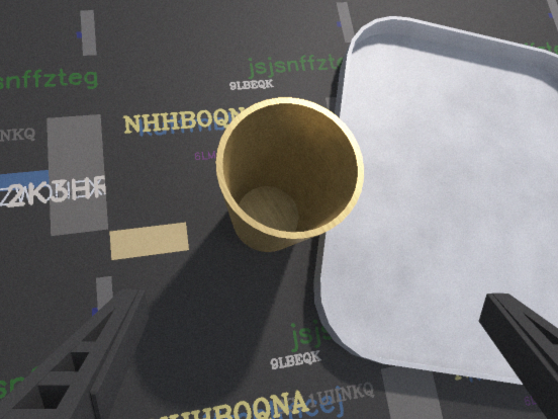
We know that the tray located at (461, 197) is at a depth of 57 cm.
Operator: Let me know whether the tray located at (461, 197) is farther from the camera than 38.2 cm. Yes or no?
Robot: Yes
